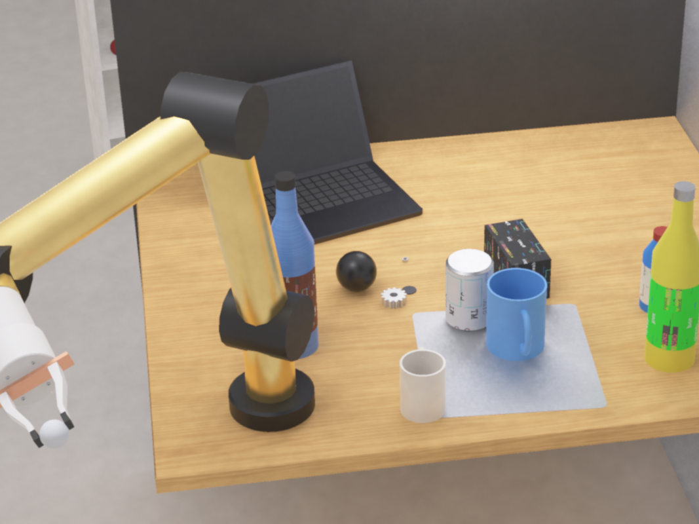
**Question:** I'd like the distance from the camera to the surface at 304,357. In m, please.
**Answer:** about 2.62 metres

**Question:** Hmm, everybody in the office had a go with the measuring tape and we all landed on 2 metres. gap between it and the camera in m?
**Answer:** 2 metres

